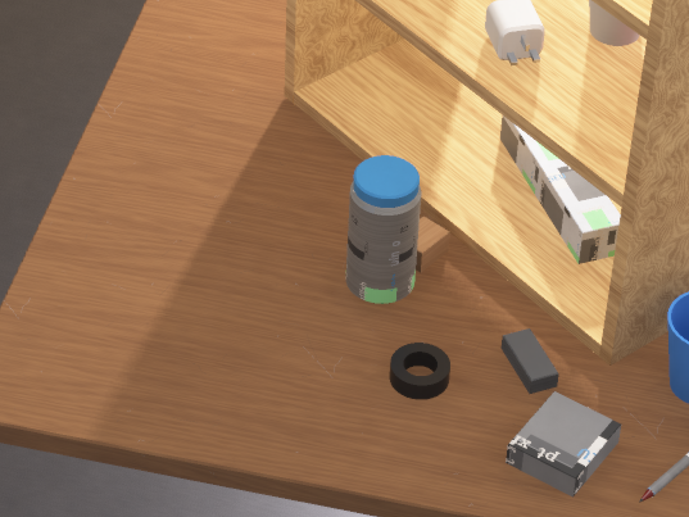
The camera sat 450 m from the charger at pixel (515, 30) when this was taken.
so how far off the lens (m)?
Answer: It looks closer to 2.35 m, so I'd double-check that 450 m.
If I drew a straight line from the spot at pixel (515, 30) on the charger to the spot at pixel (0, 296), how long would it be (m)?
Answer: 1.22 m.
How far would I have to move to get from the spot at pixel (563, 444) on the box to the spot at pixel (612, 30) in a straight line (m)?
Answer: 0.4 m.
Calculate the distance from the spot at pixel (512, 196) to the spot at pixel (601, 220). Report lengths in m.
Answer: 0.12 m.
